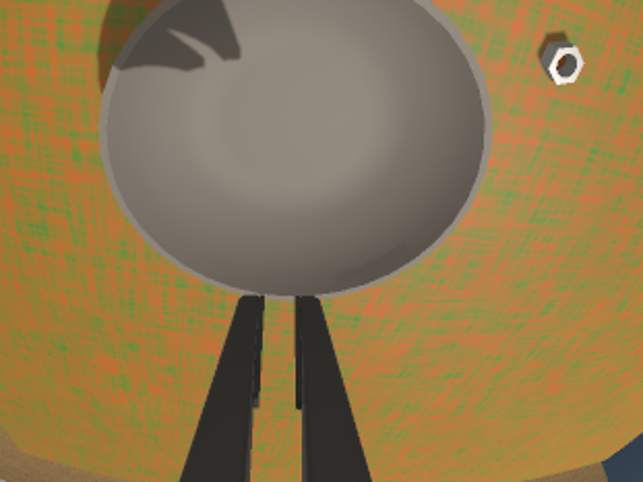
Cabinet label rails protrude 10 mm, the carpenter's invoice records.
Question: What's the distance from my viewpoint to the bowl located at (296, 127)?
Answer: about 174 mm

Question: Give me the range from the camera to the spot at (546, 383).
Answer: about 360 mm

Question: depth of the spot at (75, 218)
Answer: about 205 mm

